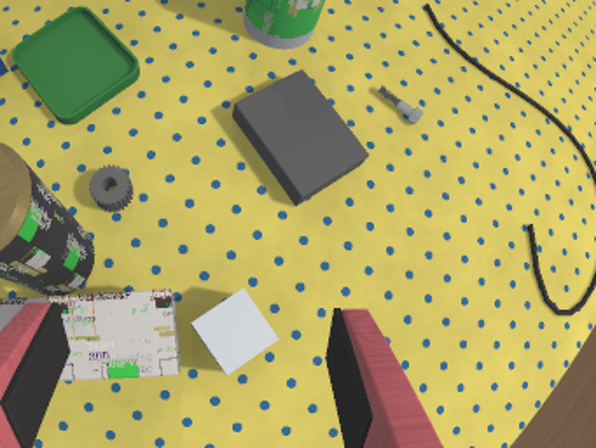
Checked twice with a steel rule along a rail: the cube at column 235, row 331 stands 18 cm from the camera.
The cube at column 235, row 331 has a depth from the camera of 18 cm.
